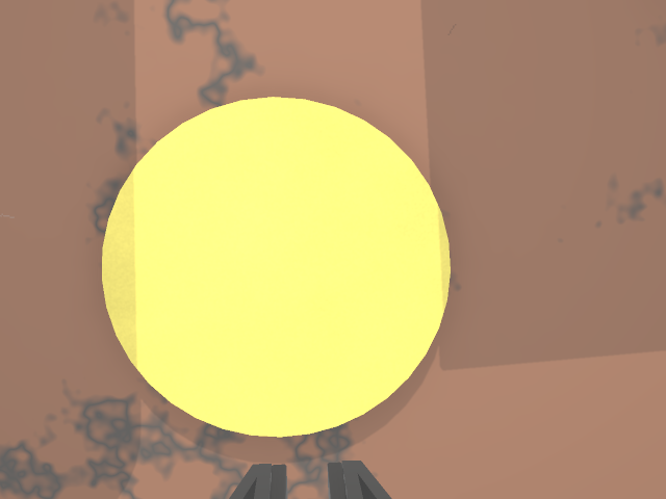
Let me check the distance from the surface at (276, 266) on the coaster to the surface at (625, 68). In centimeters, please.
9.8 cm
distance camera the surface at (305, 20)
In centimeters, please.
17.9 cm
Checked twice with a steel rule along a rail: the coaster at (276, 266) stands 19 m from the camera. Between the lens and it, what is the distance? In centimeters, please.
Roughly 18.7 cm. The 19 m figure must have the wrong number or unit.
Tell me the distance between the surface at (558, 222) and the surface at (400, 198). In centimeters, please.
4.2 cm
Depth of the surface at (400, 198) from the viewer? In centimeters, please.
18.5 cm
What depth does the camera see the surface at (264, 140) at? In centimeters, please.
18 cm
